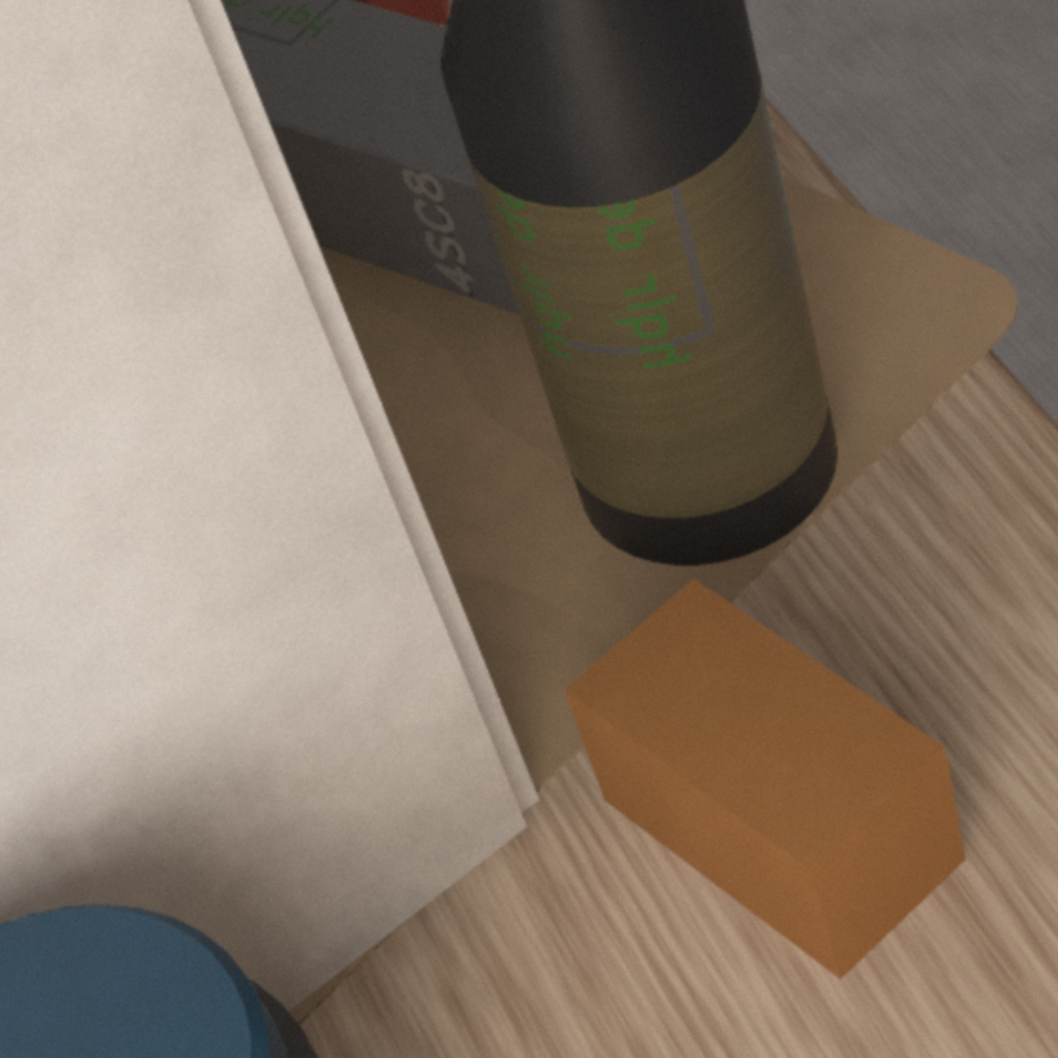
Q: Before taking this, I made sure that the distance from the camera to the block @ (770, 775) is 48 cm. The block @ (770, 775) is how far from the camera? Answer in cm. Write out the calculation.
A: Depth = 48.0 cm (your figure)
There's nothing to calculate: the depth is 48.0 cm.
